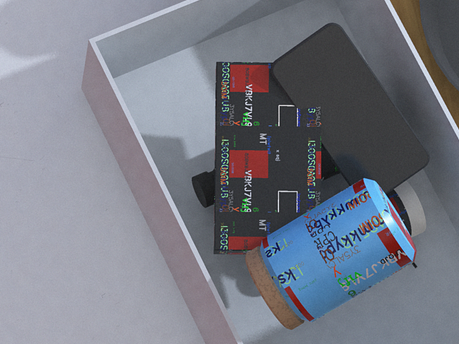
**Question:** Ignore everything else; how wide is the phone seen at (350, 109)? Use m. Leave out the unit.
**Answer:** 0.07

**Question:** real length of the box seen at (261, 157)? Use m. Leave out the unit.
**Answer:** 0.15

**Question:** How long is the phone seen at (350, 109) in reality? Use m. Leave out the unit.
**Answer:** 0.15

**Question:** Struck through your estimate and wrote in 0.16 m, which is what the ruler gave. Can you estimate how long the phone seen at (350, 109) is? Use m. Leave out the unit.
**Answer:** 0.16

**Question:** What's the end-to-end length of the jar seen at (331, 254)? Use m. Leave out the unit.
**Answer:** 0.14

